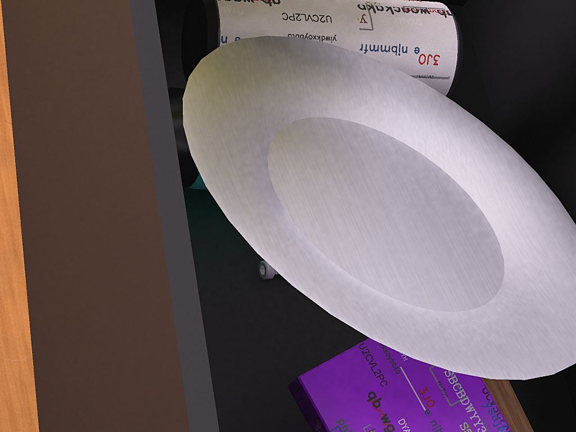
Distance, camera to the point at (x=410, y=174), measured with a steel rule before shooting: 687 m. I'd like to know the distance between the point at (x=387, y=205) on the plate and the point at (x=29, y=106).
approximately 183 millimeters
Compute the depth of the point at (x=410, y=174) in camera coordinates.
687 m can't be right. It looks like about 687 millimeters.
